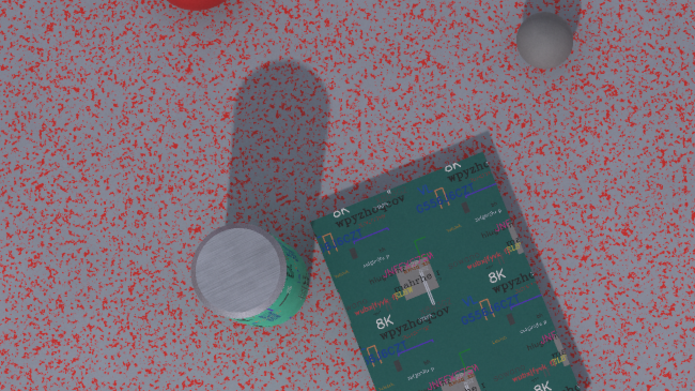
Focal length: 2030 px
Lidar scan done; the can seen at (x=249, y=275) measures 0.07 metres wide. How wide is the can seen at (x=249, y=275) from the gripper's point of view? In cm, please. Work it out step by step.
Physical size = 7.0 cm (your figure)
Answer: 7.0 cm
